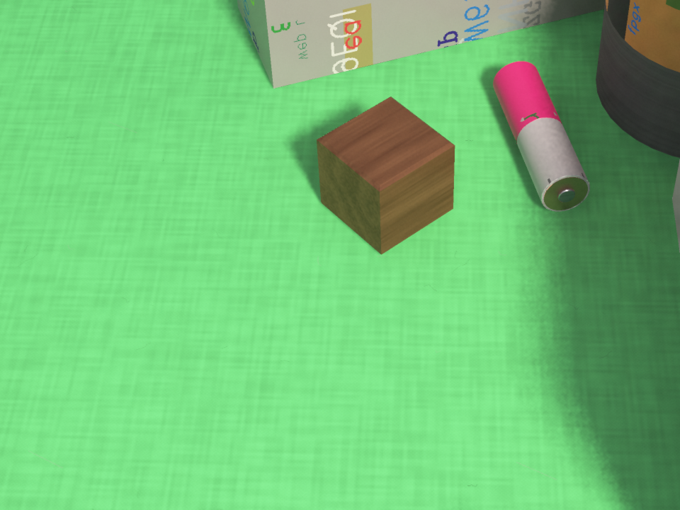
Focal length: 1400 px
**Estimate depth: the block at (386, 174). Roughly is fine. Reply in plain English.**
Somewhere near 48 centimetres.

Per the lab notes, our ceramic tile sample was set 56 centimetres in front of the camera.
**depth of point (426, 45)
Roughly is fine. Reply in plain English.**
Roughly 57 centimetres from the viewpoint.

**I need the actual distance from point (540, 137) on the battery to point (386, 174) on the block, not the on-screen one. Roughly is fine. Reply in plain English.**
Close to 7 centimetres.

